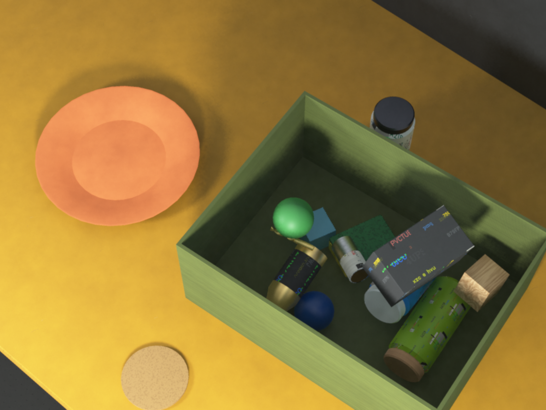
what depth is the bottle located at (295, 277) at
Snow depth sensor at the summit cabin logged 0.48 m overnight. 1.46 m
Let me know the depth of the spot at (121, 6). 1.8 m
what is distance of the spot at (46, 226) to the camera 1.59 m
